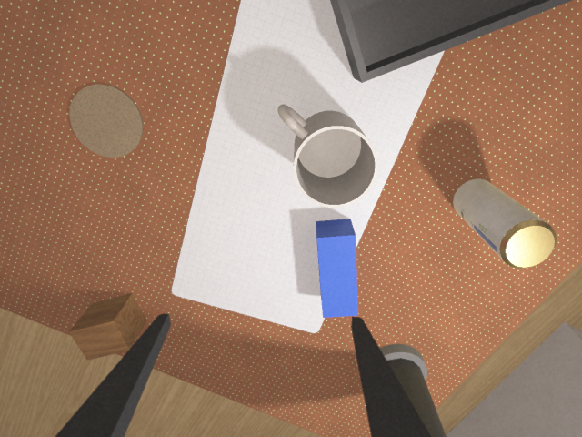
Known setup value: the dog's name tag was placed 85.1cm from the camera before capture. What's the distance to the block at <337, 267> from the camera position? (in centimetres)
48.3
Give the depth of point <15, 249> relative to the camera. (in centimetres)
53.8
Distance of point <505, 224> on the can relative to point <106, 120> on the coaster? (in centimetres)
45.3
